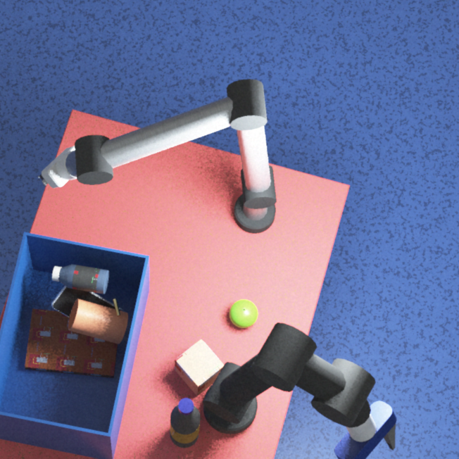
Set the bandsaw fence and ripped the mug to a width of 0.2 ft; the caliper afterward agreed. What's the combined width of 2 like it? 0.4 ft
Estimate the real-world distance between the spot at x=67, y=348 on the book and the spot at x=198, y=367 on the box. 0.9 ft
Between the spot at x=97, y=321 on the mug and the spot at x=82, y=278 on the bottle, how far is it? 0.3 ft
